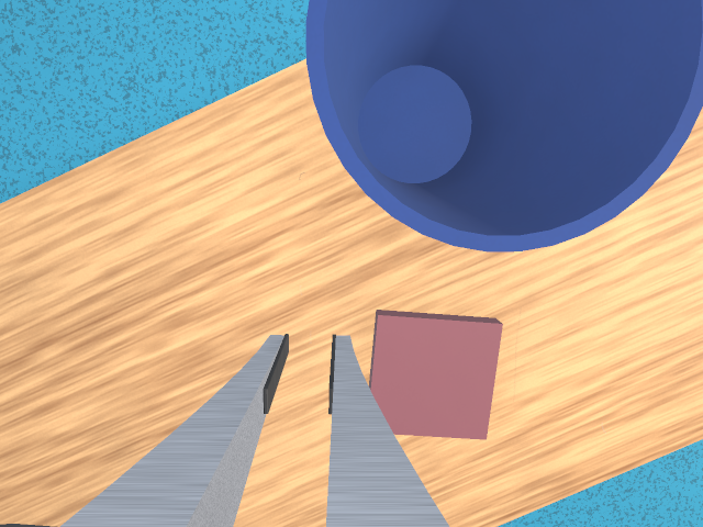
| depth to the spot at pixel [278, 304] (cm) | 18.6 |
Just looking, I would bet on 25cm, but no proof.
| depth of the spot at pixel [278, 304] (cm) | 18.6 |
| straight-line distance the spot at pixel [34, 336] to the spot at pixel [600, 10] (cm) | 22.1 |
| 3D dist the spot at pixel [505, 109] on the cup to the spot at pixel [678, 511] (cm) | 20.8 |
